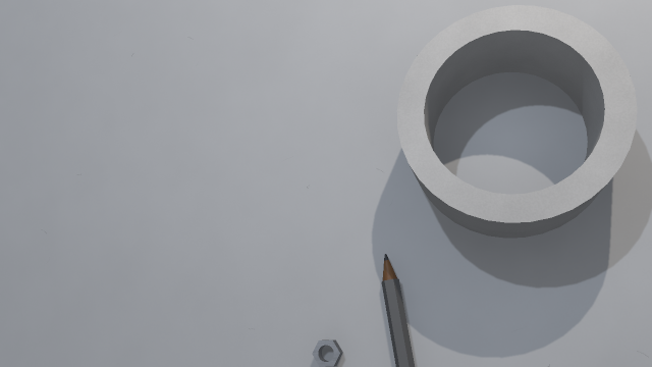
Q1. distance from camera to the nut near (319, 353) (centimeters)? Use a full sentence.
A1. The camera is separated from the nut near (319, 353) by 30.3 centimeters.

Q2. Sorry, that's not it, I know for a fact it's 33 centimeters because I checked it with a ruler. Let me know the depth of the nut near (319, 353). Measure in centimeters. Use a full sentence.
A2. Seen from the camera, the nut near (319, 353) lies at a depth of 33 centimeters.

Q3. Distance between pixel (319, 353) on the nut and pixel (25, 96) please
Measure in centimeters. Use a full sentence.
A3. The direct distance between pixel (319, 353) on the nut and pixel (25, 96) works out to 28.6 centimeters.

